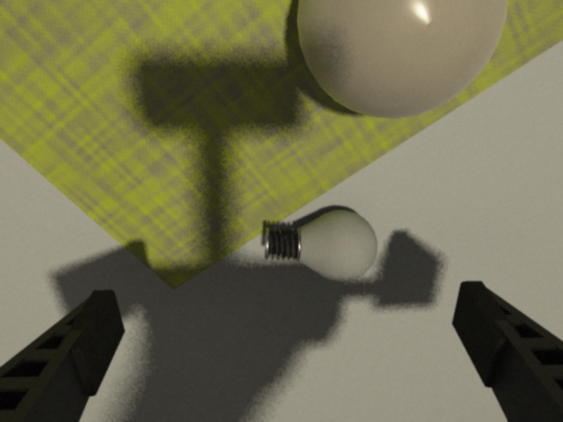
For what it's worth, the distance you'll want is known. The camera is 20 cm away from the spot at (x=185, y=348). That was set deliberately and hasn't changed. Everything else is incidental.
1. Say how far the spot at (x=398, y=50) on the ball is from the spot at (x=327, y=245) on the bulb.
7.4 cm
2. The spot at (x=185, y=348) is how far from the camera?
20 cm
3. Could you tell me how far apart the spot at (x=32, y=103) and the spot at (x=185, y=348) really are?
12.5 cm
